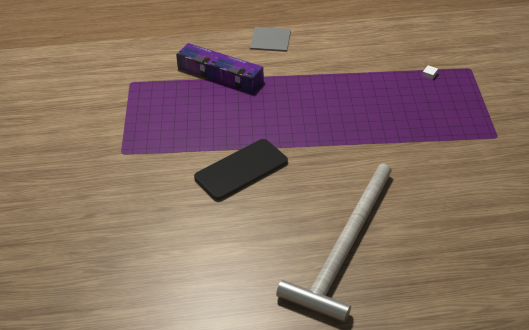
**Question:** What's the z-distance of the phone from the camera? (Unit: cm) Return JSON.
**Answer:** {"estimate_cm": 138}

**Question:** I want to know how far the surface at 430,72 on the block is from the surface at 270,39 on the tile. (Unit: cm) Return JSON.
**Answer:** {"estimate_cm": 35}

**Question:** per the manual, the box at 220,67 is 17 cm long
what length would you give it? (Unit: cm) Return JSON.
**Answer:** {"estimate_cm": 17}

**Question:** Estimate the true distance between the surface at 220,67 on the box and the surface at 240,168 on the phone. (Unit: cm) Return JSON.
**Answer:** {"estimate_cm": 24}

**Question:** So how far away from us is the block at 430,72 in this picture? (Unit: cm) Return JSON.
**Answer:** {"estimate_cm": 144}

